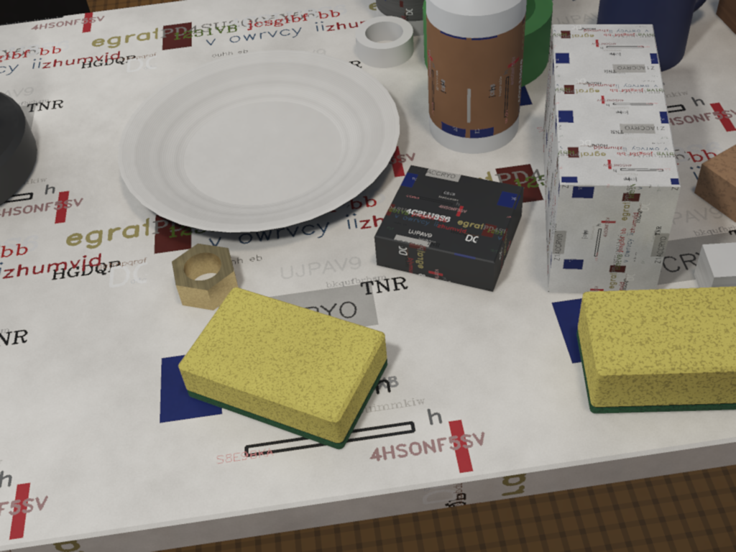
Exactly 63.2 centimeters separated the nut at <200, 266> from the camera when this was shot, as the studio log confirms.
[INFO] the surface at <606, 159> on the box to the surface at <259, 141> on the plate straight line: 28.8 centimeters
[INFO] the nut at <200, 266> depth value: 63.2 centimeters
